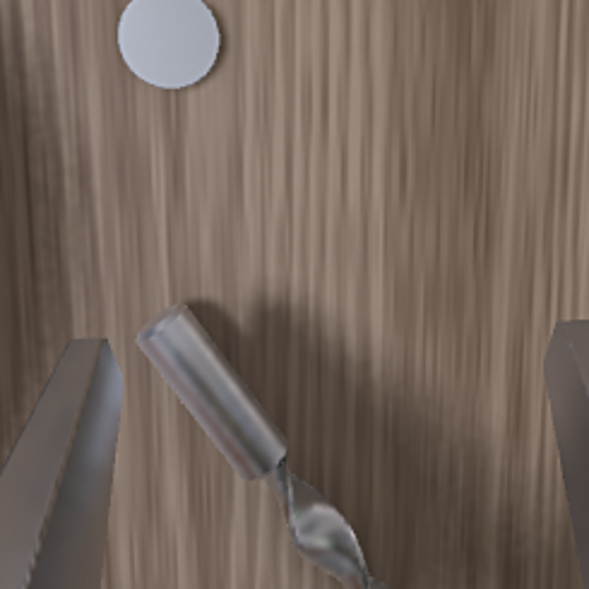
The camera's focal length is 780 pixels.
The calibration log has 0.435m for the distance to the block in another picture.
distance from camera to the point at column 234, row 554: 0.174m
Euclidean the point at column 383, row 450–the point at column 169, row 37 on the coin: 0.097m
